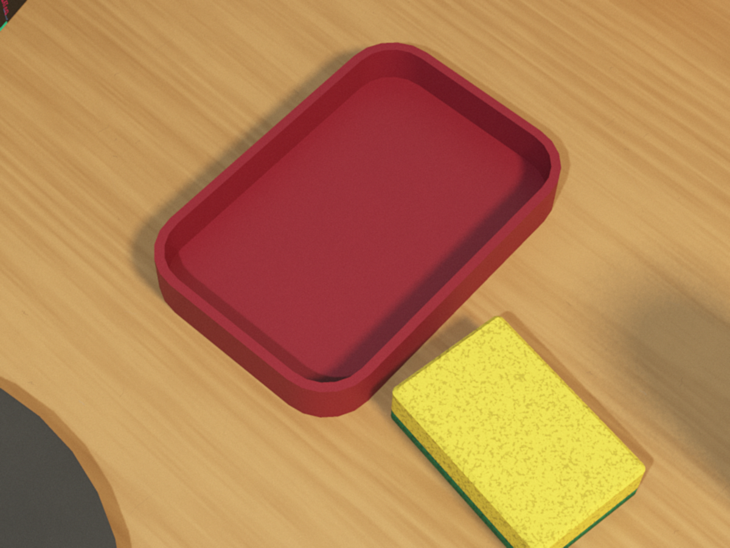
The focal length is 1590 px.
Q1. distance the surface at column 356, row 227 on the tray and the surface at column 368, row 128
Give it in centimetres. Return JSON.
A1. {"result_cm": 5.5}

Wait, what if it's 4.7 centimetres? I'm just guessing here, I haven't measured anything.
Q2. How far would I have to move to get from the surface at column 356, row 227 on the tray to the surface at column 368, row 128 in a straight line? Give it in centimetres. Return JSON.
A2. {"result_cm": 5.5}

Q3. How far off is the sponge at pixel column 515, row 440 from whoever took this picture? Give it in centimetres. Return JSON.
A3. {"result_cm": 63.1}

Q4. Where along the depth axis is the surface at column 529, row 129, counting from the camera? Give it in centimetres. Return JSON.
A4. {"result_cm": 71.3}

